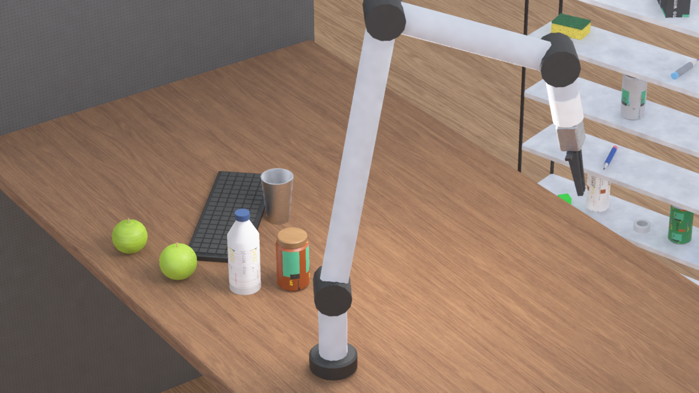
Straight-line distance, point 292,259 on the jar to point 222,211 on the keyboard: 35 cm.
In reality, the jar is 7 cm wide.
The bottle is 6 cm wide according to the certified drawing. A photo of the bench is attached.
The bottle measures 6 cm across.
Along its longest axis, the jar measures 12 cm.
